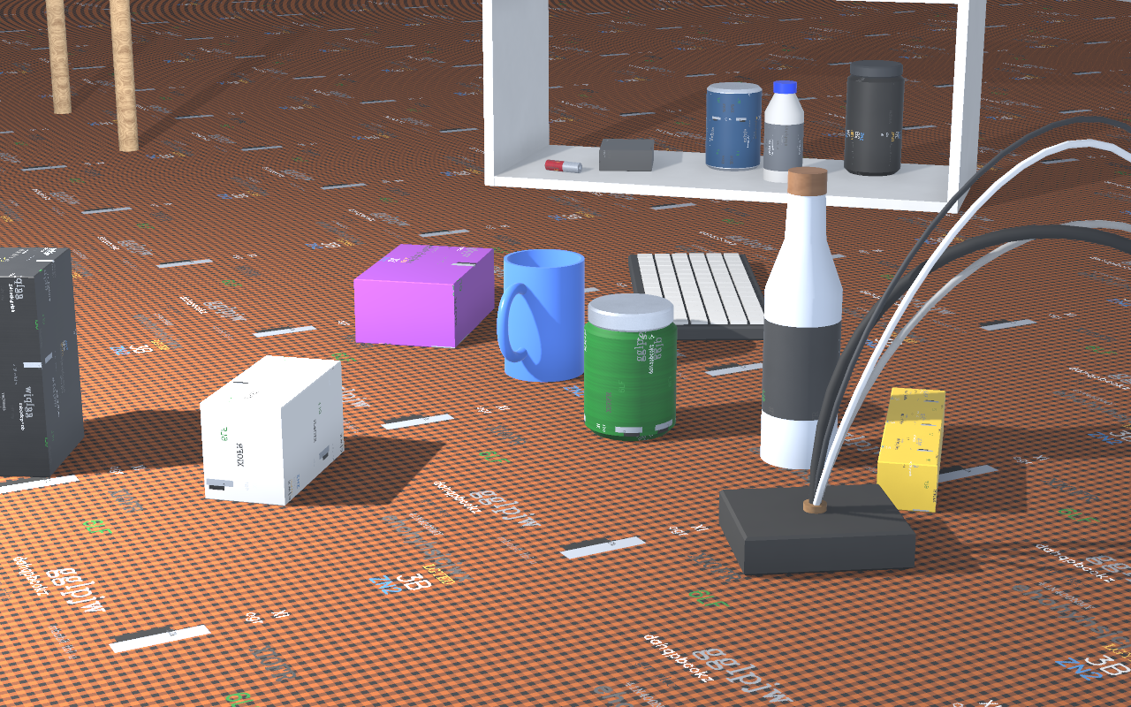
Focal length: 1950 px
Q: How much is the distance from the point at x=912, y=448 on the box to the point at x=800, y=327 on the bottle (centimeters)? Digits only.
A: 13
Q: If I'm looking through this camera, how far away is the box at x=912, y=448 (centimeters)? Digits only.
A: 146
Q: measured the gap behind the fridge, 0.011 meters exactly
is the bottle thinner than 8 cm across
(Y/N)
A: Y
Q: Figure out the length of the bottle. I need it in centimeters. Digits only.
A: 24
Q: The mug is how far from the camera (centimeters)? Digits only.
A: 173
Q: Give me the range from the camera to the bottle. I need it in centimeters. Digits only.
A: 149
